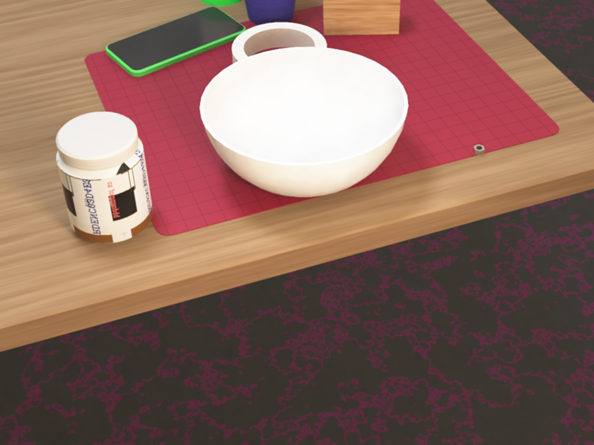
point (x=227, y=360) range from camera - 72.3 inches
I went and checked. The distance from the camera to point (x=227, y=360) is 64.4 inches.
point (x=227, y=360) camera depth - 64.4 inches
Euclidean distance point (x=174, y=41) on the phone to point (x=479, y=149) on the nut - 12.9 inches
